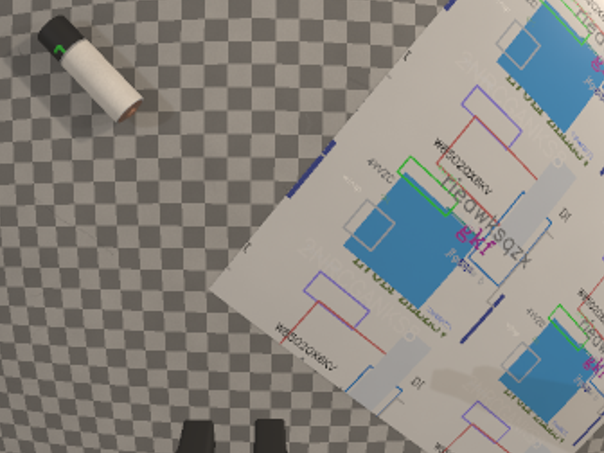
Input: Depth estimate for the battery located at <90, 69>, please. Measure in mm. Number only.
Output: 183
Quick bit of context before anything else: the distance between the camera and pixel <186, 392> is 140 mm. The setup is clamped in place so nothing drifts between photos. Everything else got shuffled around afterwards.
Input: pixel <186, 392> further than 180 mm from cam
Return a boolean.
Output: False
